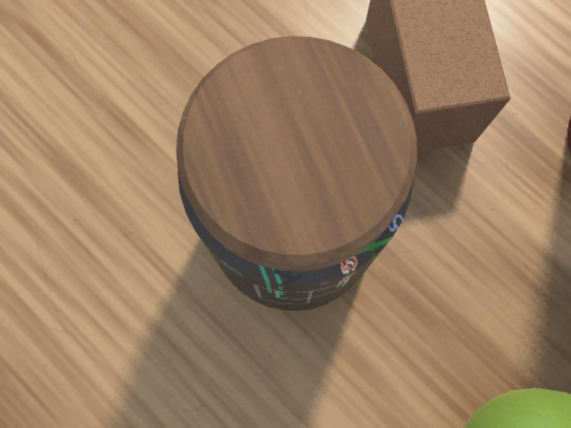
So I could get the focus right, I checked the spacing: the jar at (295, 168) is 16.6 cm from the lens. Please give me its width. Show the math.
Depth ≈ 16.6 cm (from the question)
Edges: (195, 88), (388, 242)
Apparent span = sqrt((388 - 195)^2 + (242 - 88)^2) = 247 px
Focal length ≈ 650 px
True span = depth * apparent span / focal length = 16.6 * 247 / 650 = 6.3 cm
